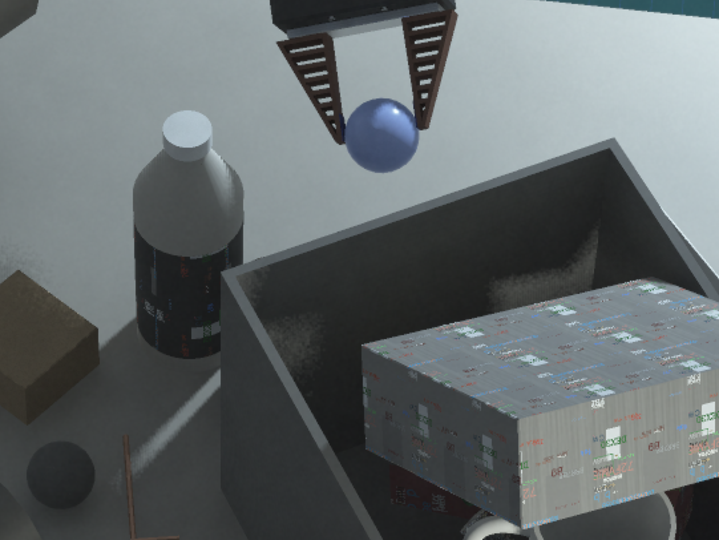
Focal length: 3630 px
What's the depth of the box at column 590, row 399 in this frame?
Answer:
1.95 m.
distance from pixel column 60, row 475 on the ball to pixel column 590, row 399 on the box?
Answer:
0.44 m.
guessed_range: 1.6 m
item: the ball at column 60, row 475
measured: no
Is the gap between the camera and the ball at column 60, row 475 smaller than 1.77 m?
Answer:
No.
